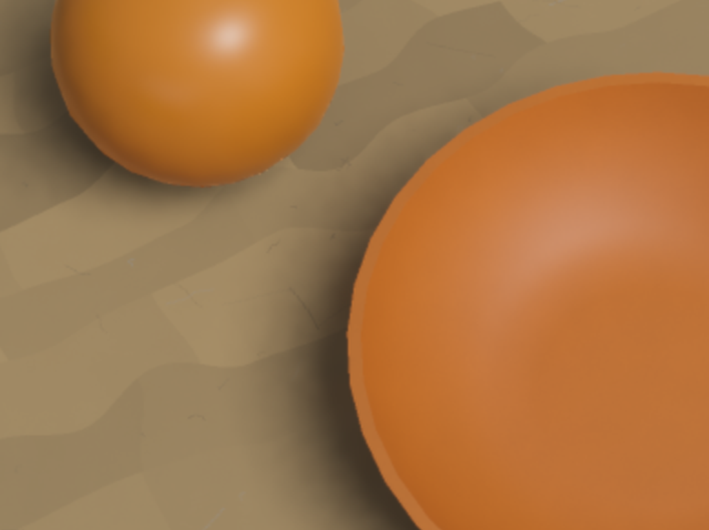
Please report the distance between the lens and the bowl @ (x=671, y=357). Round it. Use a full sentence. The camera sees the bowl @ (x=671, y=357) at a depth of 48 centimetres.
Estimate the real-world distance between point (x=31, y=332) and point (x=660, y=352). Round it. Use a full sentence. A straight line from point (x=31, y=332) to point (x=660, y=352) would be 15 centimetres long.
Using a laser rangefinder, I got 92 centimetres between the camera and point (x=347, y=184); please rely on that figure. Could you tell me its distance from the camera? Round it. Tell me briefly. The depth at point (x=347, y=184) is 92 centimetres.
